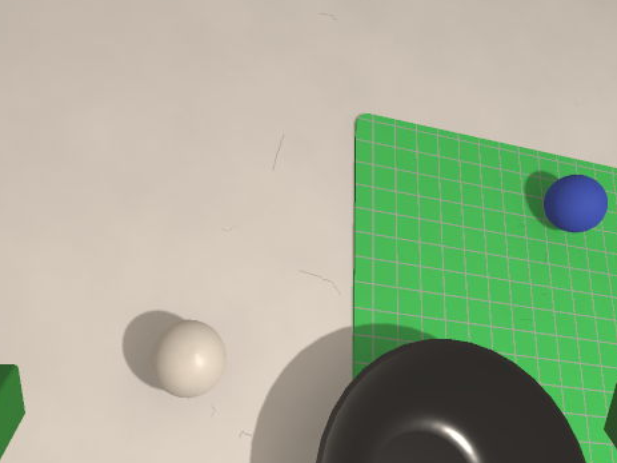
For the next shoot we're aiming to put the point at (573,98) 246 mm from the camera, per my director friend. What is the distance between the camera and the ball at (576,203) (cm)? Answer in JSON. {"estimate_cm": 44.7}
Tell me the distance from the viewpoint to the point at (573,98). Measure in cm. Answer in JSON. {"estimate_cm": 53.4}
